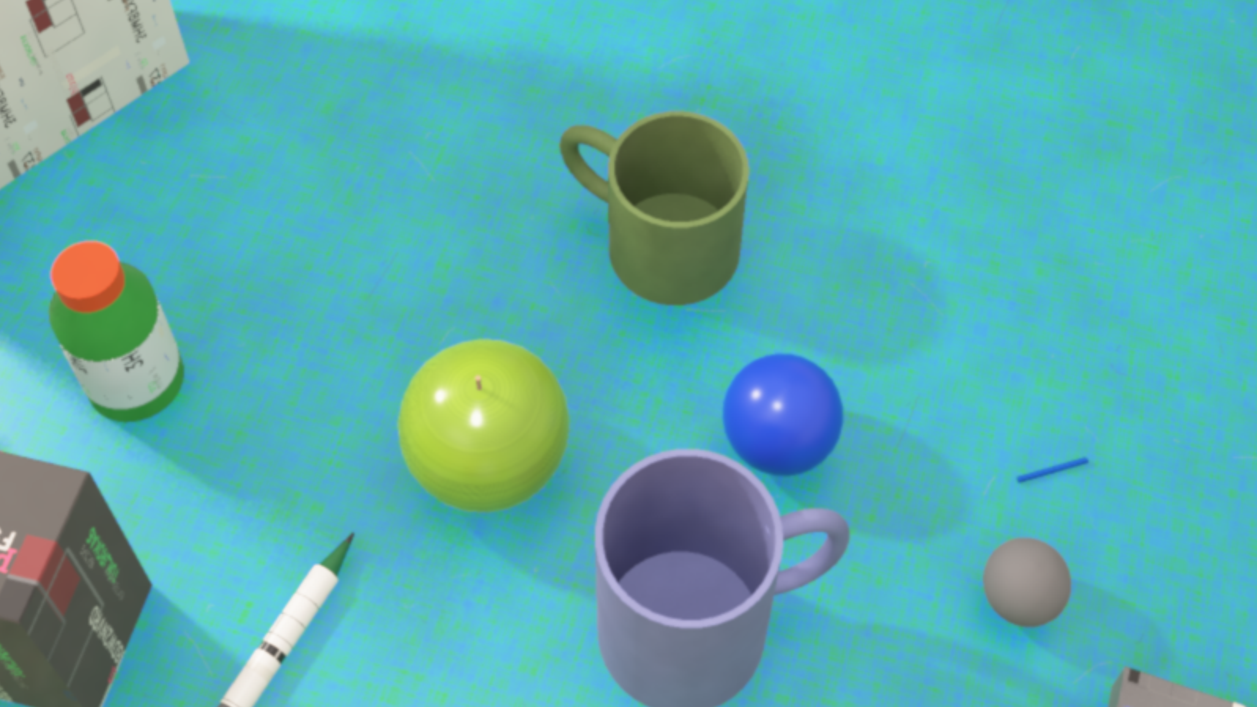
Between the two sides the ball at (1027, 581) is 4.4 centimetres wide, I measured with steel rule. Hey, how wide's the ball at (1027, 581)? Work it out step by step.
Physical size ≈ 4.4 cm, as given
There's nothing to calculate: the width is 4.4 cm.
